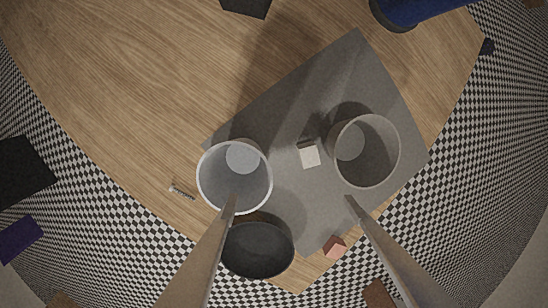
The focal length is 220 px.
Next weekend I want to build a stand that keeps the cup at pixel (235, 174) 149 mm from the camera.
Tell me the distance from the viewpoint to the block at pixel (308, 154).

The depth is 278 mm.

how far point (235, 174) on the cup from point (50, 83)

I'd say 436 mm.

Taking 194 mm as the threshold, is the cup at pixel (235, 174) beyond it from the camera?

yep

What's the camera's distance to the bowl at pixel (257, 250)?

About 337 mm from the camera.

